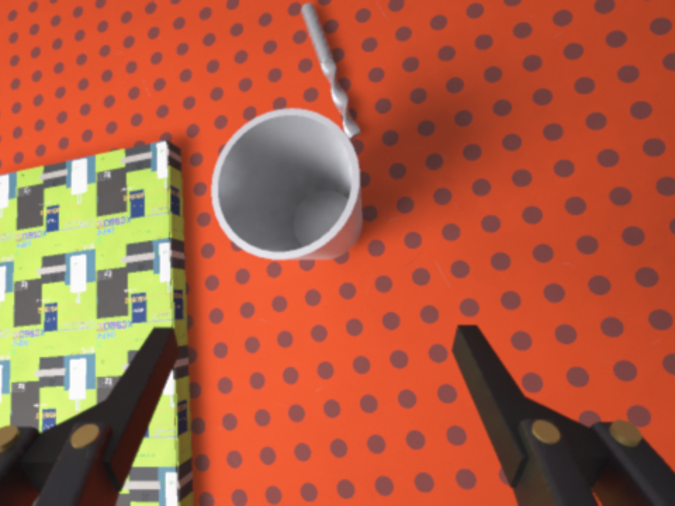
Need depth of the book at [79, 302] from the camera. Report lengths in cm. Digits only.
26

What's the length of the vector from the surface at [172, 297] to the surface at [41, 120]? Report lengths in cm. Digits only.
20

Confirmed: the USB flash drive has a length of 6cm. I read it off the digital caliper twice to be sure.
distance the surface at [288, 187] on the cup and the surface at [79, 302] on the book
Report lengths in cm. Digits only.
17

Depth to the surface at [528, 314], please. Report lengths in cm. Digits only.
22

